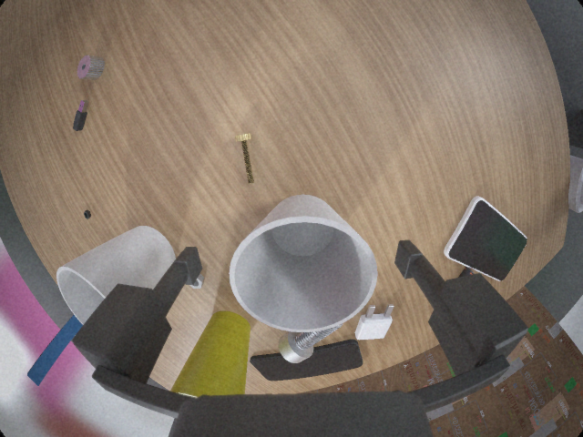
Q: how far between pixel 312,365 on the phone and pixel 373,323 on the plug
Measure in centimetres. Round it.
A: roughly 12 cm
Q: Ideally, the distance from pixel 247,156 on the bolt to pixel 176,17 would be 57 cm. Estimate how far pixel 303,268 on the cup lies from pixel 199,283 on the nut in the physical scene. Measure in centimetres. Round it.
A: Close to 11 cm.
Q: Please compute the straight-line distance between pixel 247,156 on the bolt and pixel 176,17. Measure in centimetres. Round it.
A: They're about 15 cm apart.
